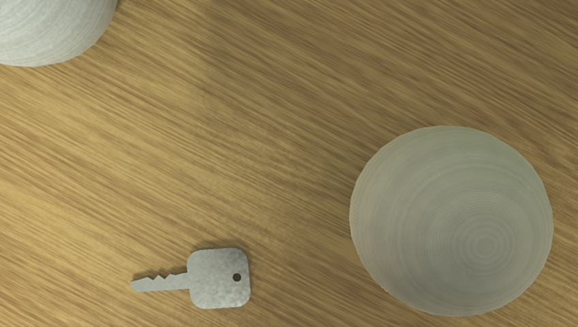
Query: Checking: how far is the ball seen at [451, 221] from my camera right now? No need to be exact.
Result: 0.11 meters
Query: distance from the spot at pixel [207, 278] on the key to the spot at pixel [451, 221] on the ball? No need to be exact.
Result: 0.11 meters
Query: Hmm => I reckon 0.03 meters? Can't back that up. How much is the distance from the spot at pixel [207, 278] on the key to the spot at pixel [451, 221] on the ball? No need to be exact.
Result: 0.11 meters
